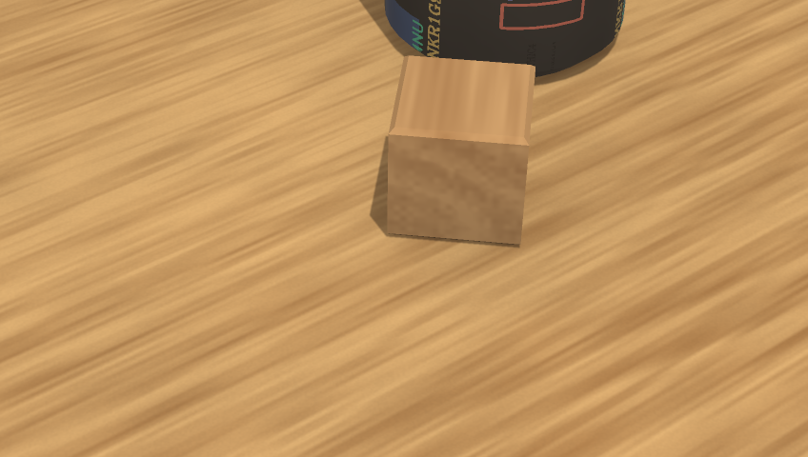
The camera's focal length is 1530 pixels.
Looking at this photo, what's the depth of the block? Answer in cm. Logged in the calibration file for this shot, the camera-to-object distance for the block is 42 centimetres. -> That's given as 42 centimetres.
